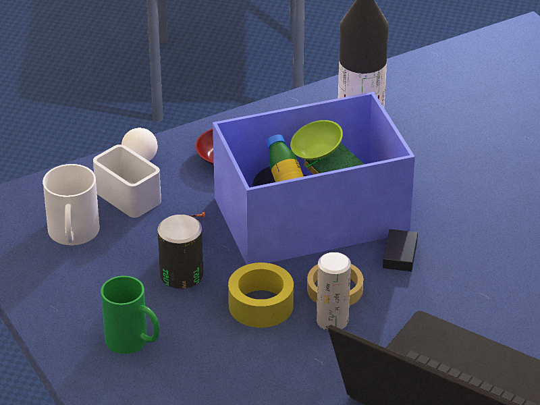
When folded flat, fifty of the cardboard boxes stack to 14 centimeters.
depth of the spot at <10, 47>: 497 centimeters.
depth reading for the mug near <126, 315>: 276 centimeters.
